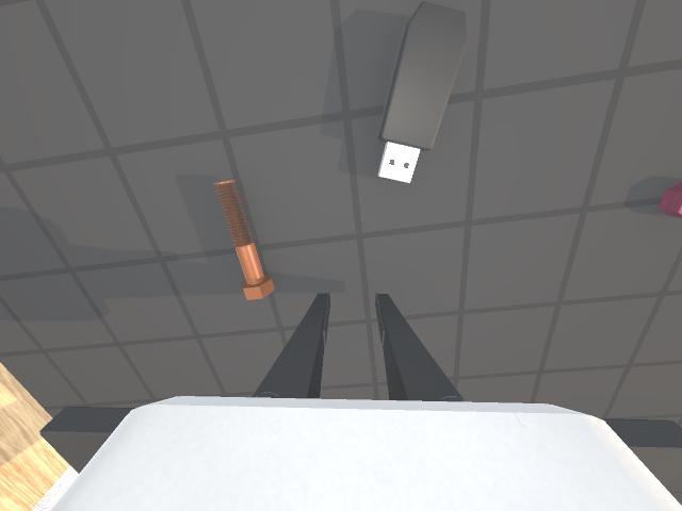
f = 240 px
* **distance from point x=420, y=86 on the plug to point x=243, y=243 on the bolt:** 84 millimetres
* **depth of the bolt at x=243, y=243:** 97 millimetres
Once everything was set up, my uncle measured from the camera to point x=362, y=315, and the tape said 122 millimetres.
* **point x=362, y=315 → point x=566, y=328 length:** 105 millimetres
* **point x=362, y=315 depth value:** 122 millimetres
